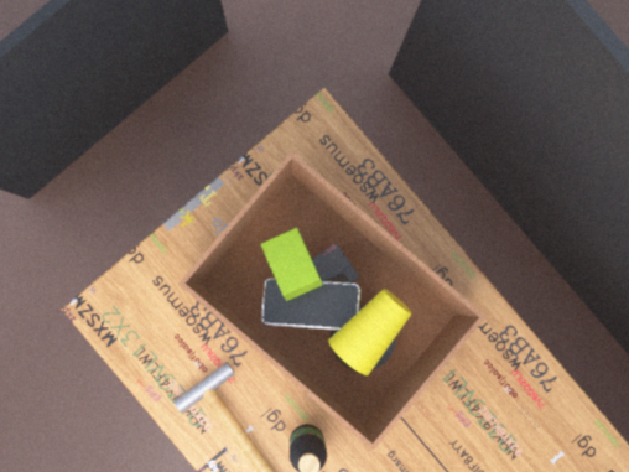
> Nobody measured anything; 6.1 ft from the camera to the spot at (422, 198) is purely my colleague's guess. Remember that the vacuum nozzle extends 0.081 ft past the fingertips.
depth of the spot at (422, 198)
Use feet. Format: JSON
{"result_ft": 7.7}
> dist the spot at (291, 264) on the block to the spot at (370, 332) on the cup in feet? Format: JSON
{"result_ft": 0.5}
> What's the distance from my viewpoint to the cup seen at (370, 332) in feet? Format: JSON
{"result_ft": 4.8}
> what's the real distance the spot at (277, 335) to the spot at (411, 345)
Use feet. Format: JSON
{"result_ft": 0.7}
